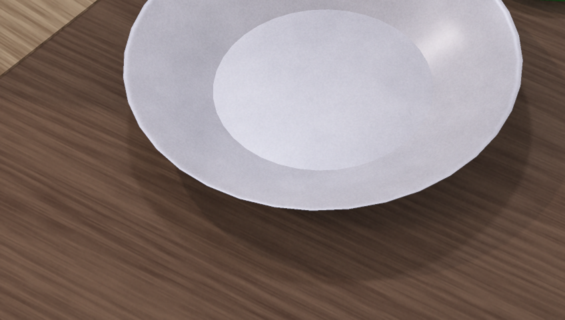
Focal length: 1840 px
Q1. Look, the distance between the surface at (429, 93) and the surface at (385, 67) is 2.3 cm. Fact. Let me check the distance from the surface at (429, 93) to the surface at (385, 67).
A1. 2.3 cm.

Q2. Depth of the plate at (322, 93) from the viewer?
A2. 74.7 cm.

